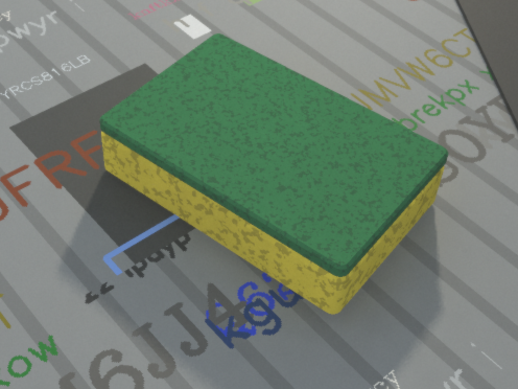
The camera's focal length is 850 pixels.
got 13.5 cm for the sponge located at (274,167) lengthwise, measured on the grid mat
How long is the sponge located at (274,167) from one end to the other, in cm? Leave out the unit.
13.5

